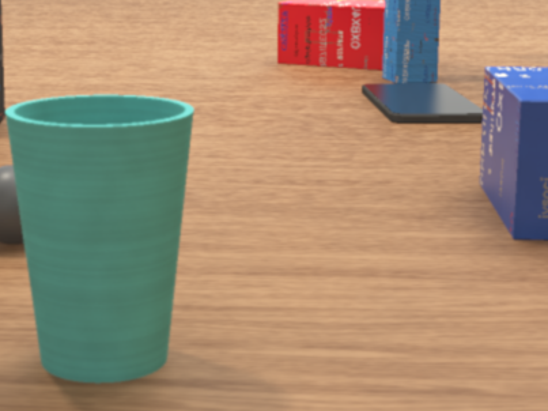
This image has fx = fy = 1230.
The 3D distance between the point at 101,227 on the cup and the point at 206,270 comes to 6 inches.
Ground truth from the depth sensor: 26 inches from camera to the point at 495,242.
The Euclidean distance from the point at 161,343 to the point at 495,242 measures 10 inches.
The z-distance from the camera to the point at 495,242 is 26 inches.
